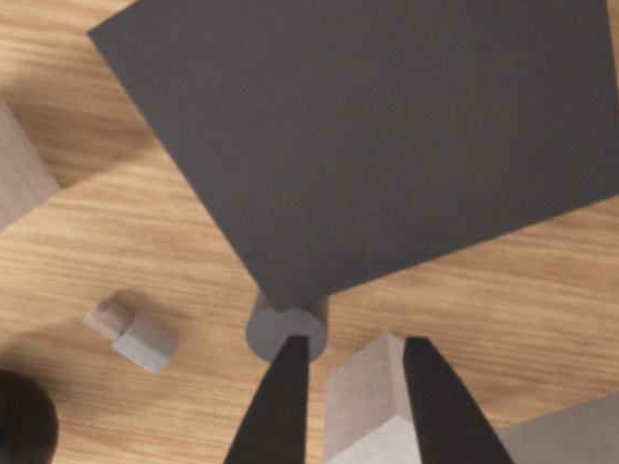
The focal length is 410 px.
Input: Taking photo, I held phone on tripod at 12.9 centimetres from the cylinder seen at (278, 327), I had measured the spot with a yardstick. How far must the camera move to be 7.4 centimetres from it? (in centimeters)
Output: 5.5 centimetres
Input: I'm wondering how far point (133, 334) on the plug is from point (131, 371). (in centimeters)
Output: roughly 4 centimetres
